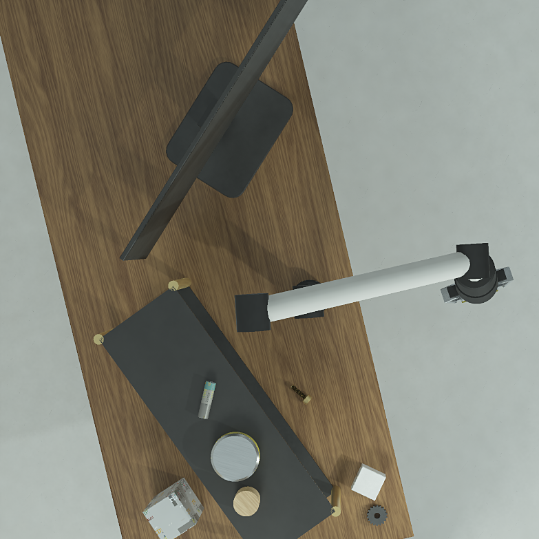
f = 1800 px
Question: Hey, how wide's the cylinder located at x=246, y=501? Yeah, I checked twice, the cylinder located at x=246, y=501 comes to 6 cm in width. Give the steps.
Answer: Actual size ≈ 6.0 cm, as given
There's nothing to calculate: the width is 6.0 cm.
